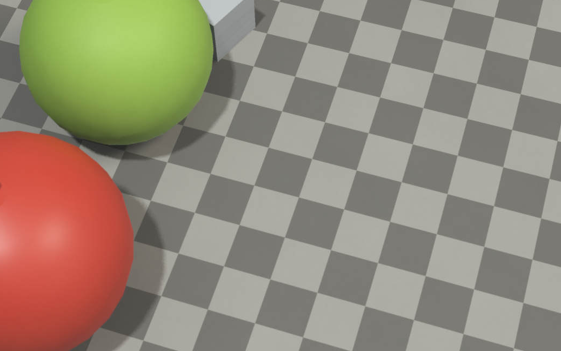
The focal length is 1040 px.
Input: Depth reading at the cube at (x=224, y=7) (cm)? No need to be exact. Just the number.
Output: 35
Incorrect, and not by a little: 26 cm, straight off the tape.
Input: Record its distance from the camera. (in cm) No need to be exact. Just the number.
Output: 26
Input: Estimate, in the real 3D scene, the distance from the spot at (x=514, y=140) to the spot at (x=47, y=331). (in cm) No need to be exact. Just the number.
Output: 12
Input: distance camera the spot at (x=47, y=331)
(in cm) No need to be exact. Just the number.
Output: 20
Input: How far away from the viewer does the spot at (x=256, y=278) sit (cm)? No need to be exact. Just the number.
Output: 24
